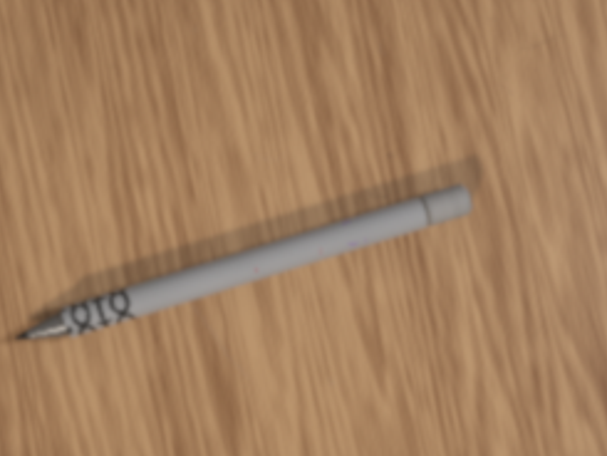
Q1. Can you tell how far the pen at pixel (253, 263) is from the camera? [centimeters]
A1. 24.8

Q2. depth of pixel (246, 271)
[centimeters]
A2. 24.8

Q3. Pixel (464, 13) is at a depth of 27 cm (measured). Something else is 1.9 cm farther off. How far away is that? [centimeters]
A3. 28.9

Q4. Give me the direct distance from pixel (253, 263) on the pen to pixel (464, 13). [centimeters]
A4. 9.4

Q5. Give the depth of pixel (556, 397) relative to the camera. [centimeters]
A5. 25.6

